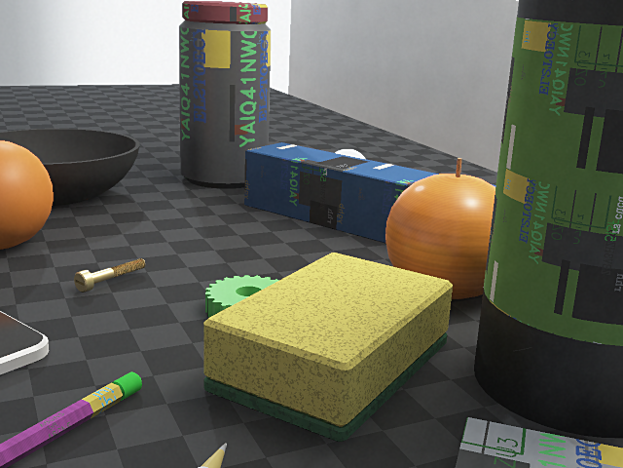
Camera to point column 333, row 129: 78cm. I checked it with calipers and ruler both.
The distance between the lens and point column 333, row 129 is 78cm.
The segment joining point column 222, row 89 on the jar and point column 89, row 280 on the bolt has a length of 20.6cm.
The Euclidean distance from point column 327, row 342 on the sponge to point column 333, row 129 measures 55.1cm.
